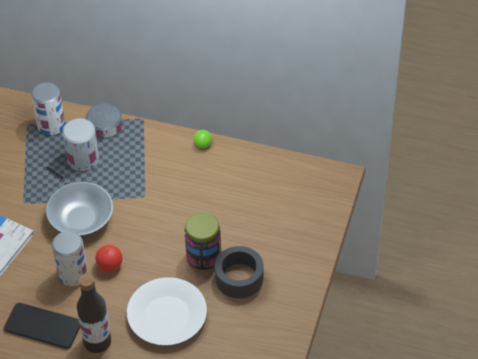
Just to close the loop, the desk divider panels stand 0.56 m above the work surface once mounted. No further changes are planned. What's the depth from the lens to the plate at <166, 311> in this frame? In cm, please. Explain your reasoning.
True size ~ 16.8 cm
Edges: (127, 311), (205, 311)
Size in the image = 205 - 127 = 78 px
Focal length ~ 1400 px
Distance from the camera = focal length * true size / size in the image = 1400 * 16.8 / 78 = 301.5 cm
